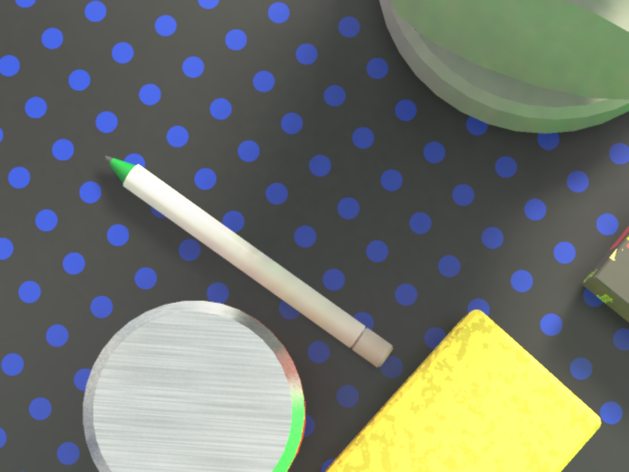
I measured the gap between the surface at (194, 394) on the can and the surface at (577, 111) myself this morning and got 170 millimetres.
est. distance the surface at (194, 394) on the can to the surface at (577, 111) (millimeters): 170
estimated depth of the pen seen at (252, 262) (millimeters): 494
